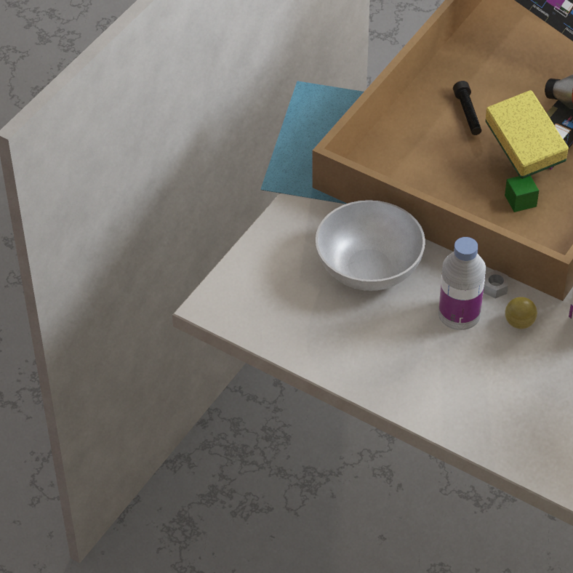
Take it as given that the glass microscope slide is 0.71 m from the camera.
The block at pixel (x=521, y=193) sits 2.58 m from the camera.
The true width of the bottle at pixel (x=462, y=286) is 0.05 m.
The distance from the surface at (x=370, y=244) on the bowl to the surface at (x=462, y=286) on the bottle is 0.21 m.
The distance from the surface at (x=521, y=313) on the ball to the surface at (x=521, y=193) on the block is 0.22 m.
